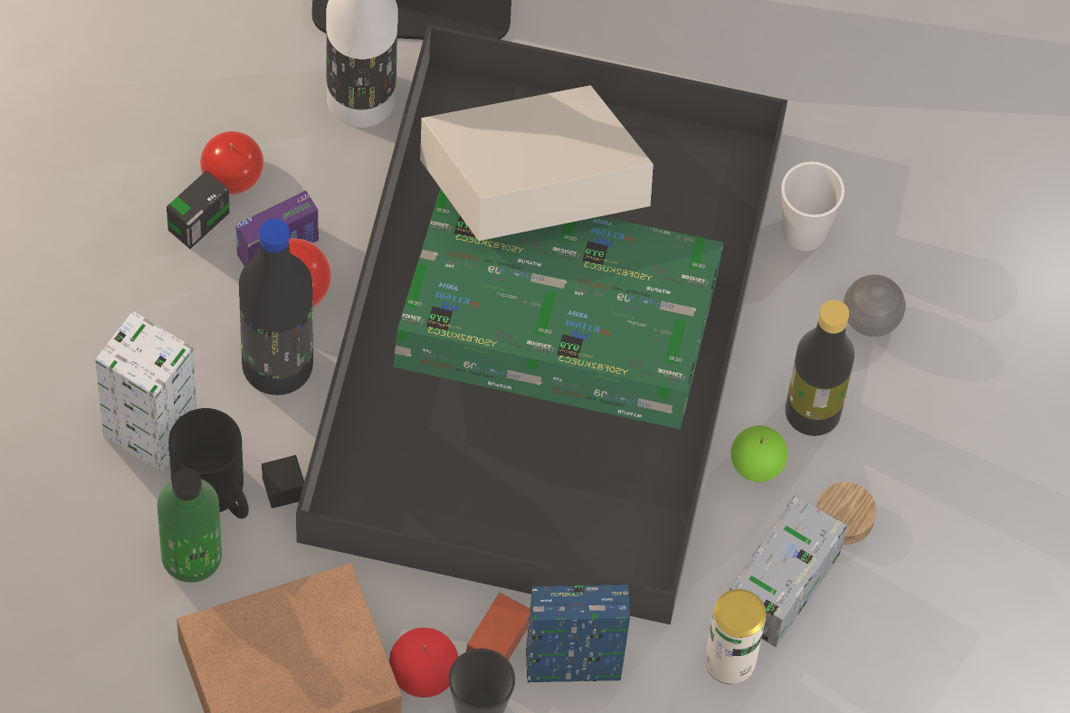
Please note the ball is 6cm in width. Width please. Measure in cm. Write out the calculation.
Physical span ~ 6.0 cm (from the question)
There's nothing to calculate: the width is 6.0 cm.
